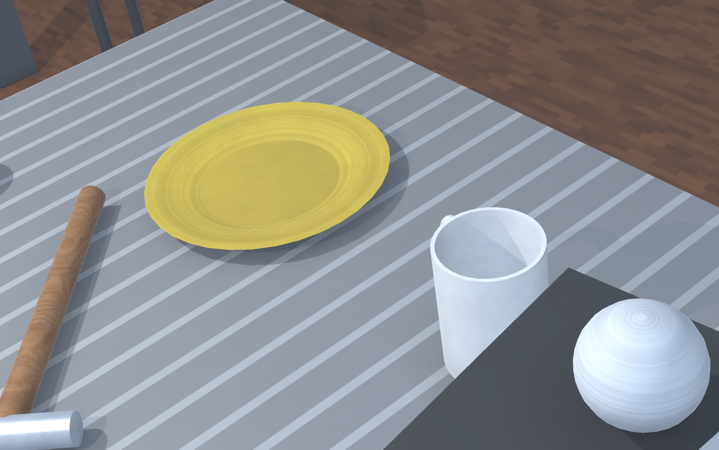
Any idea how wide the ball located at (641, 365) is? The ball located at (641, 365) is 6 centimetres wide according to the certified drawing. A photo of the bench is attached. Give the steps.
True size = 6.0 cm, as given
Answer: 6.0 cm
